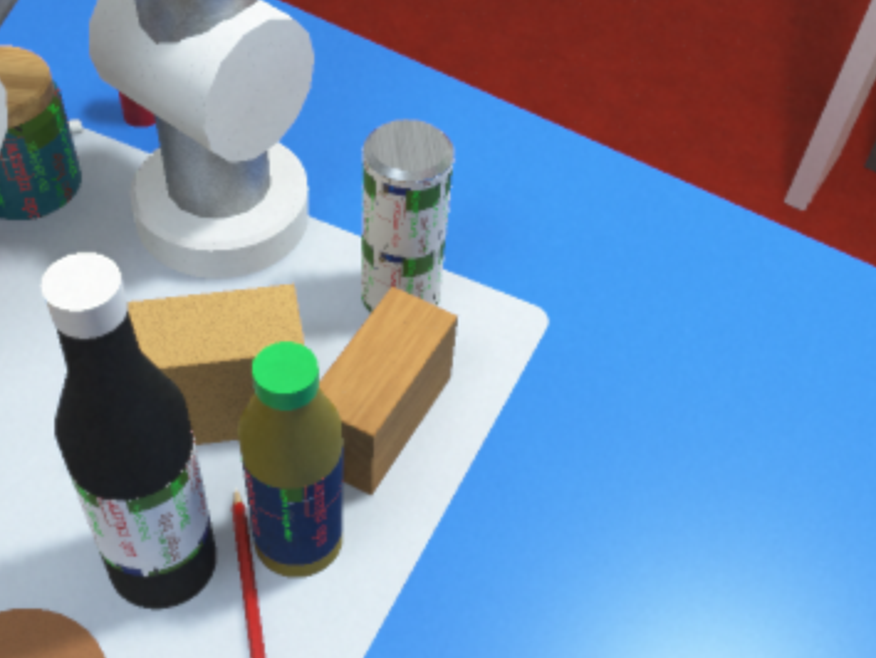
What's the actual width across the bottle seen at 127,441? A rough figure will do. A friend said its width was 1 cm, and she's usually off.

6 cm.

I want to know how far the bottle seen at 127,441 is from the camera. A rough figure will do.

47 cm.

